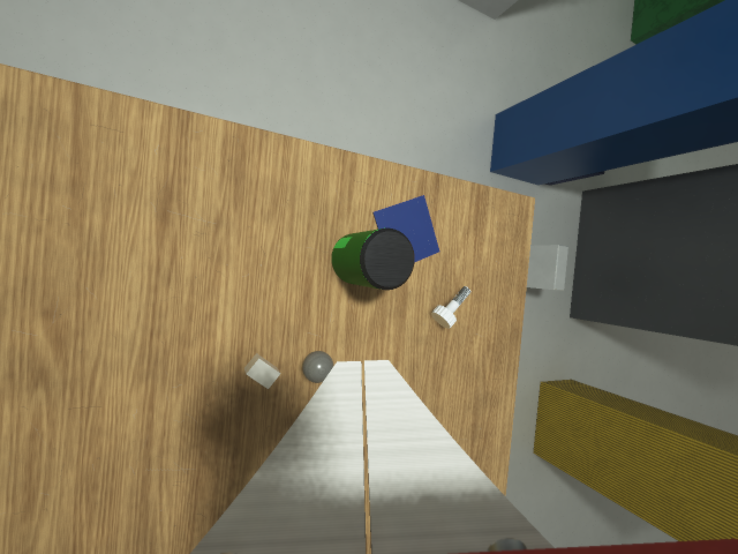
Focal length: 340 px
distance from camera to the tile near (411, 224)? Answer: 540 millimetres
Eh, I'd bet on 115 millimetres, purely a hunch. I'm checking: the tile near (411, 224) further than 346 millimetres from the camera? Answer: Yes
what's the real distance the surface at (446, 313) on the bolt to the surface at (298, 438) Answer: 482 millimetres
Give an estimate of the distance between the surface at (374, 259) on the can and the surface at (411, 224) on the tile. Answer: 168 millimetres
